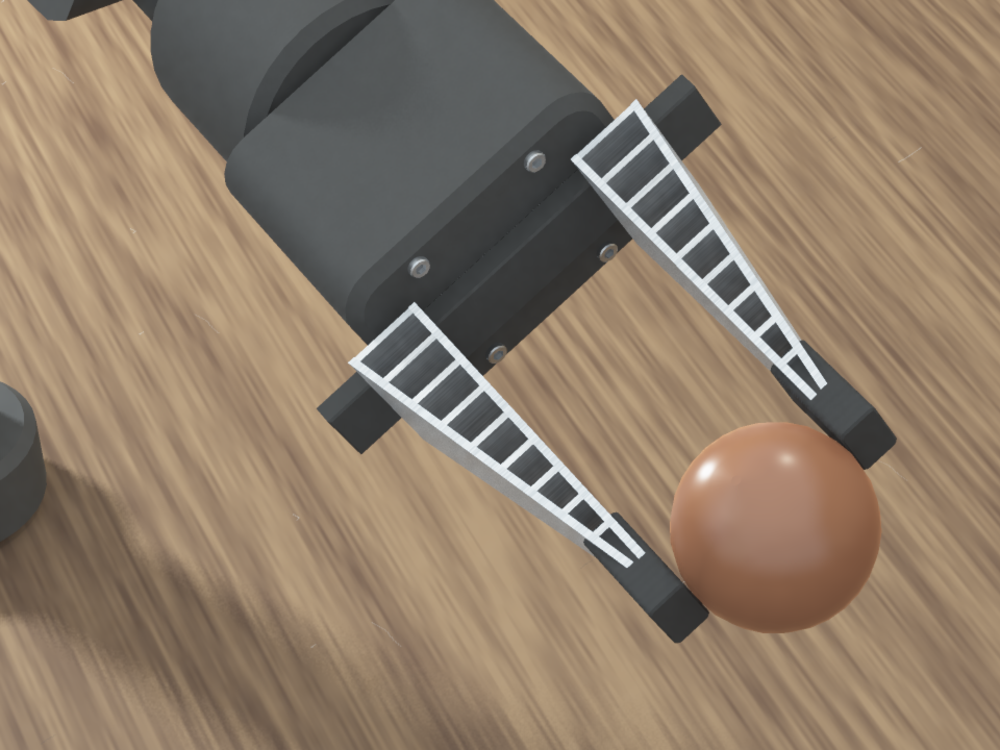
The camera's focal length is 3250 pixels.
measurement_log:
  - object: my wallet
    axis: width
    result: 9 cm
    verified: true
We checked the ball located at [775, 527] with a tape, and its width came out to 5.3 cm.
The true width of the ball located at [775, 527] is 5.3 cm.
